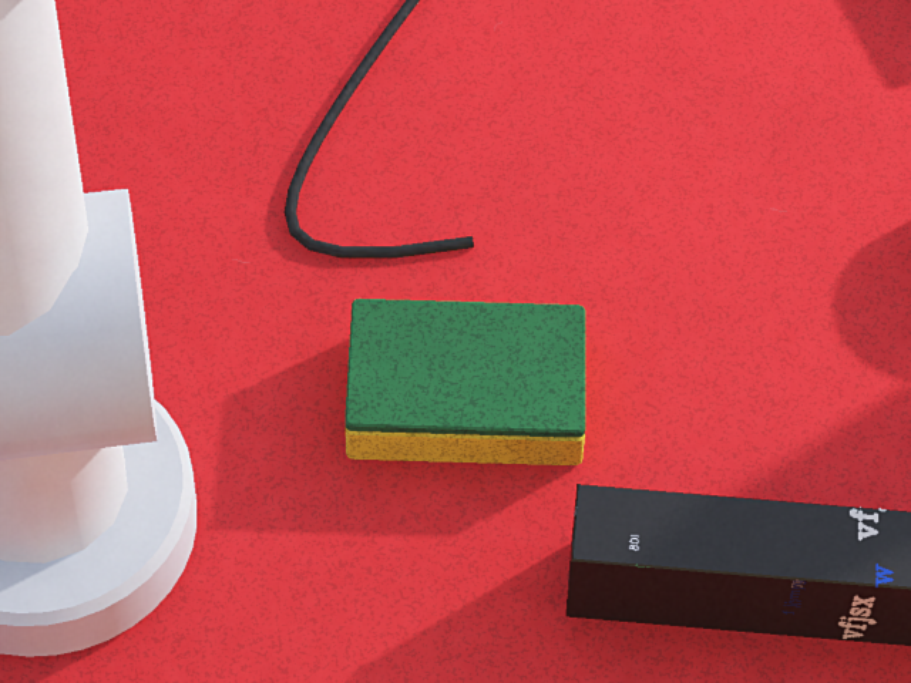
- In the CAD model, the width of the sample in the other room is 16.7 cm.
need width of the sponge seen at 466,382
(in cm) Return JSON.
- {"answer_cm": 7.4}
